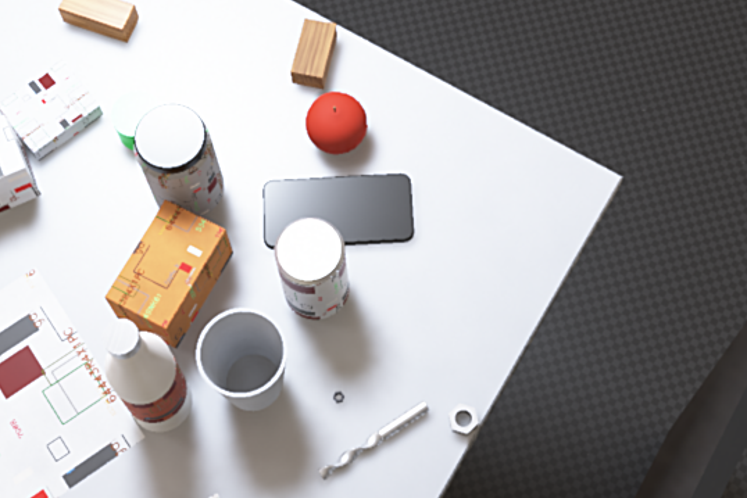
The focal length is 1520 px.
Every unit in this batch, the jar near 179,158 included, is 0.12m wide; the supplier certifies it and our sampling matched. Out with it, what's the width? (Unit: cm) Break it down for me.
Real size = 12.0 cm (given)
No estimate is needed, so the answer is 12.0 cm.
